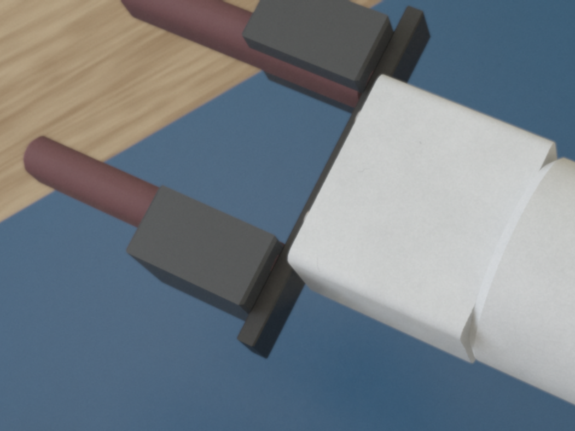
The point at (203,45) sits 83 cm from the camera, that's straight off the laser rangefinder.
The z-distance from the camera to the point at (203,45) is 83 cm.
